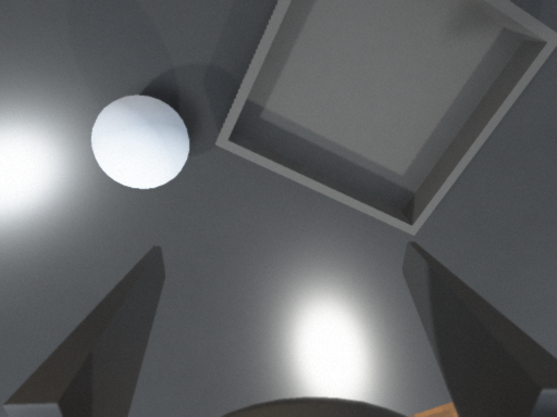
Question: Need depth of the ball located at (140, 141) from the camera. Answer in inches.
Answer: approximately 9.8 inches

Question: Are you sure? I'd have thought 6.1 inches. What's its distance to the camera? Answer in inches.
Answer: approximately 9.8 inches

